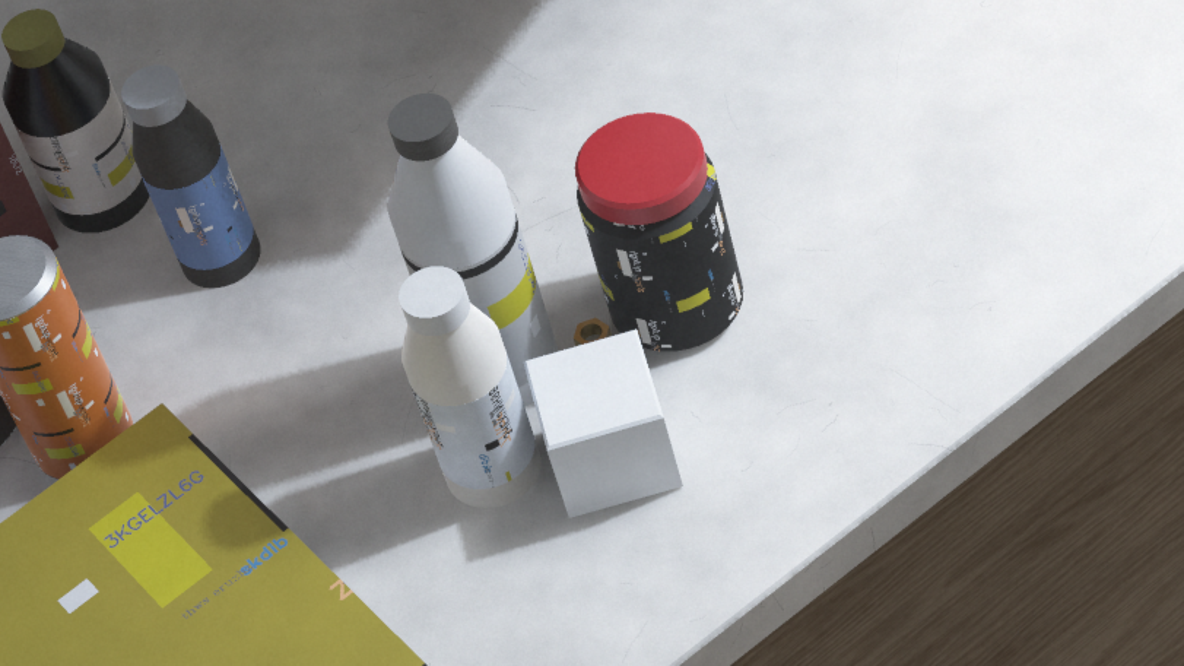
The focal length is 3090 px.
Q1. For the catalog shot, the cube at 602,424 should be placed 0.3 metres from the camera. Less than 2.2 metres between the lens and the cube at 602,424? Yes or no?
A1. Yes

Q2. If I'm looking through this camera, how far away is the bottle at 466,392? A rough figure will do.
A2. 1.4 metres

